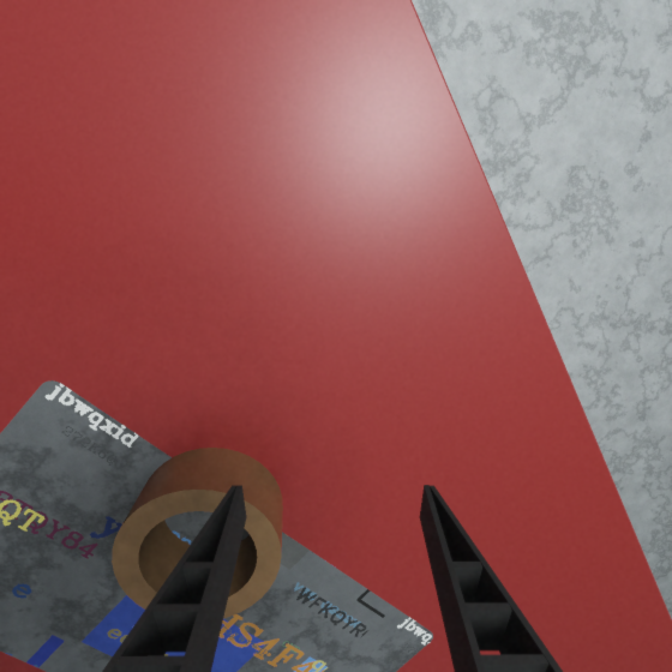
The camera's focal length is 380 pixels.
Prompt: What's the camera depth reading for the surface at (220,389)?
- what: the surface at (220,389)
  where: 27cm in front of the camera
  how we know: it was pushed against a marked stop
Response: 27cm.

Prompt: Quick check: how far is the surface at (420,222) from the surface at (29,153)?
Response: 24cm.

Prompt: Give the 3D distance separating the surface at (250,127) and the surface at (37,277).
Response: 16cm.

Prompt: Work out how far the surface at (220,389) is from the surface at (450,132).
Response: 23cm.

